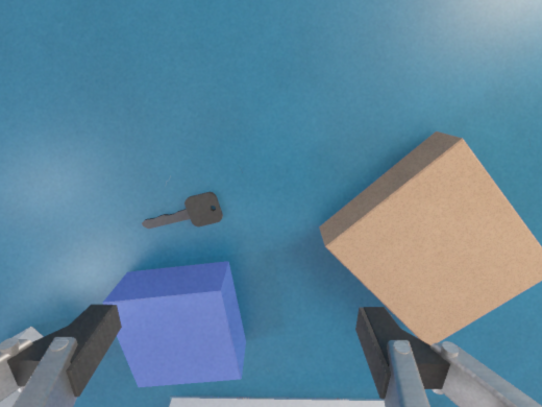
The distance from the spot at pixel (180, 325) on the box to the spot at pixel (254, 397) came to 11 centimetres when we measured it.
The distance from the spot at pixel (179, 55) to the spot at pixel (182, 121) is 3.1 centimetres.
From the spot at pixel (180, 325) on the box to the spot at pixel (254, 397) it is 11 centimetres.
